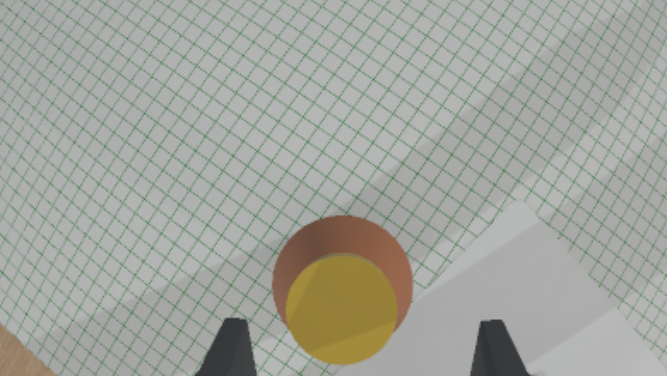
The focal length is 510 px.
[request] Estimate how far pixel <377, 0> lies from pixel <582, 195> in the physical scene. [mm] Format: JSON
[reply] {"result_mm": 181}
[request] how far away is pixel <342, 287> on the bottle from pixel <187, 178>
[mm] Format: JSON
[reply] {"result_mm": 197}
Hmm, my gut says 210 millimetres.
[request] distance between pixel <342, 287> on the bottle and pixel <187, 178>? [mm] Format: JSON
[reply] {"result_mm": 197}
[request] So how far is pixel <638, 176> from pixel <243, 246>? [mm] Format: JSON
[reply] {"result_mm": 260}
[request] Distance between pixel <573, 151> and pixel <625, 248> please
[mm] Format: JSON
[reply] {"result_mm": 74}
